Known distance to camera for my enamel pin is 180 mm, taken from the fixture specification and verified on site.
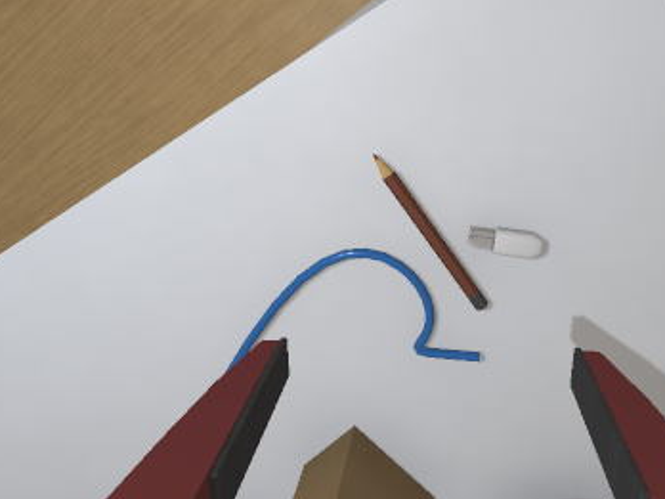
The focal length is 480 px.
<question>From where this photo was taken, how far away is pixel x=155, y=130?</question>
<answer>1171 mm</answer>
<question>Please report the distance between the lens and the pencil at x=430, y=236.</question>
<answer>288 mm</answer>
